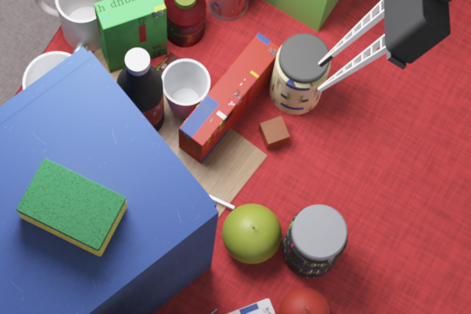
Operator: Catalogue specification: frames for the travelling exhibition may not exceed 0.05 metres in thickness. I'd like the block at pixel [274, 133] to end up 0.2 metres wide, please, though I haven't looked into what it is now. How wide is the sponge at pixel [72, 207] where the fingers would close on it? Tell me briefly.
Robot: roughly 0.07 metres
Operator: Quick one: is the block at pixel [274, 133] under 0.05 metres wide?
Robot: yes
